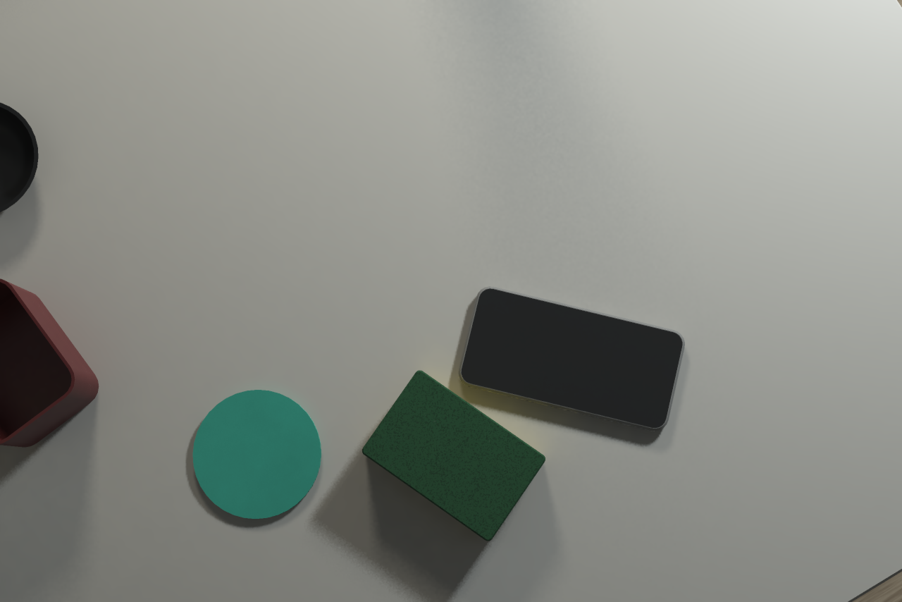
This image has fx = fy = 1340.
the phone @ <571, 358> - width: 7 centimeters
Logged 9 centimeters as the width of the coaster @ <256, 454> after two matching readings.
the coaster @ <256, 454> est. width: 9 centimeters
